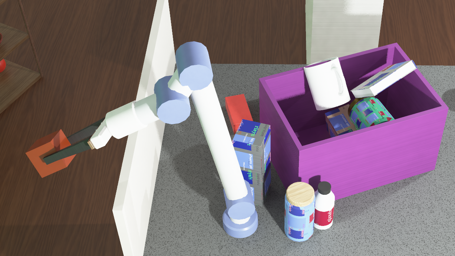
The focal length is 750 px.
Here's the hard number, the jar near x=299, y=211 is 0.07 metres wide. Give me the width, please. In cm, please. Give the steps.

Real span = 7.0 cm (your figure)
No estimate is needed, so the answer is 7.0 cm.
